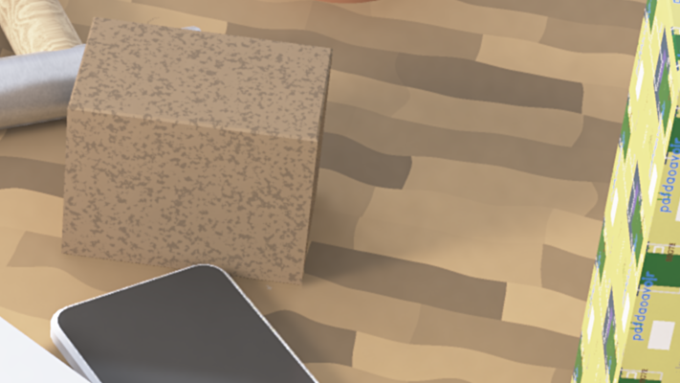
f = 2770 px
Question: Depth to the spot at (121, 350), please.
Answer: The distance from the camera to the spot at (121, 350) is 969 mm.

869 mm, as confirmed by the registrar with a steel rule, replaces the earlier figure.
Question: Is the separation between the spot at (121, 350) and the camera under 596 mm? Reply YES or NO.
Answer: NO

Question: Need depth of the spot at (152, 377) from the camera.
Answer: In camera coordinates, the spot at (152, 377) has a depth of 861 mm.

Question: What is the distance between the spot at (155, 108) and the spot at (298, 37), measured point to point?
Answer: Between the spot at (155, 108) and the spot at (298, 37), the distance is 150 mm.

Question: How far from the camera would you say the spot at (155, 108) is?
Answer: The spot at (155, 108) has a depth from the camera of 878 mm.

